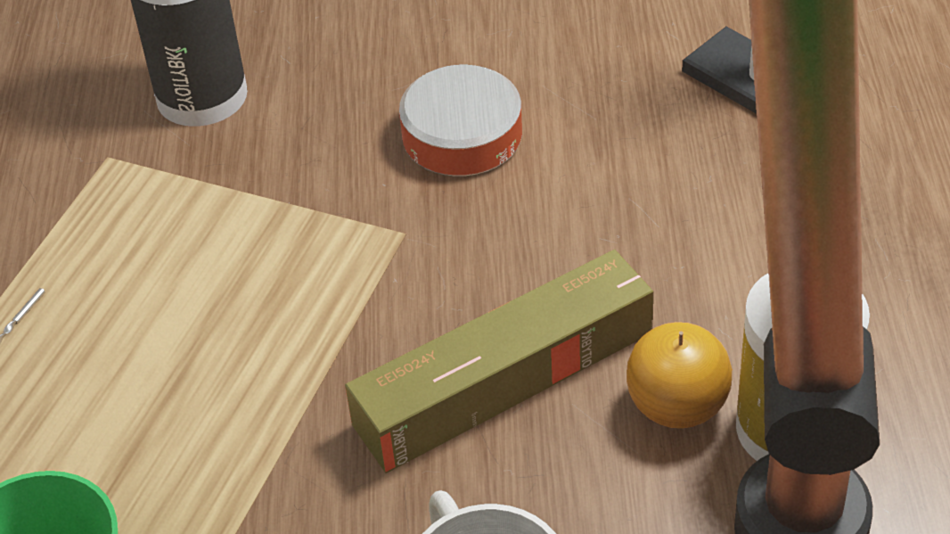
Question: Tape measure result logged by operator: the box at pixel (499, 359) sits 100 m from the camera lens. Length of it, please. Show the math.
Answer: 100 m can't be right, so I'll go by the picture.
Depth ≈ 104.9 cm
Endpoints: (357, 433), (644, 282)
Span in the image = √((644 - 357)² + (433 - 282)²) = 324 px
Focal length ≈ 1730 px
Physical span = depth × span in the image / focal length = 104.9 × 324 / 1730 = 19.6 cm
